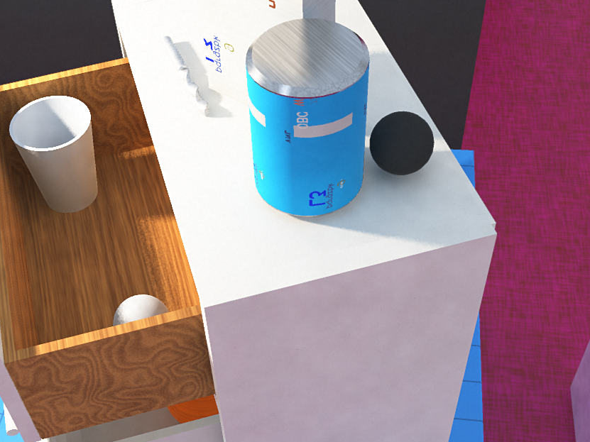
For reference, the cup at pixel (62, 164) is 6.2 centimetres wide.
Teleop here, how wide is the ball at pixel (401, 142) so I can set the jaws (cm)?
4.2 centimetres wide.
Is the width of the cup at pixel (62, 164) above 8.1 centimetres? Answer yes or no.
No
